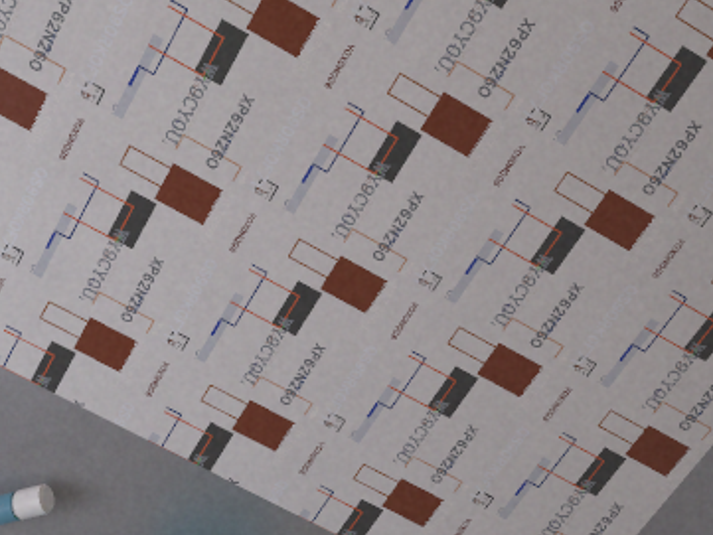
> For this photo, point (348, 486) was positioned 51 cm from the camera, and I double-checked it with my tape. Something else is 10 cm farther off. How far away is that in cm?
61 cm
